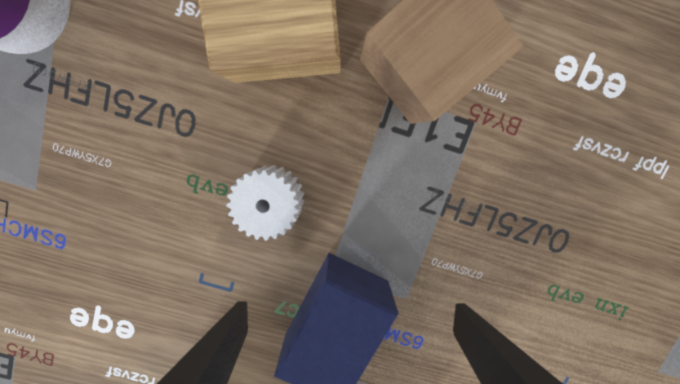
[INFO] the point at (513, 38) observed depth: 89 mm
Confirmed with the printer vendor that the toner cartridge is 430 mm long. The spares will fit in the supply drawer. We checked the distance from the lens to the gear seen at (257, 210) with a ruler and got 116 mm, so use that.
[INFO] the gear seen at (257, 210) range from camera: 116 mm
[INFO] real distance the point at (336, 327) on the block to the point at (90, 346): 128 mm
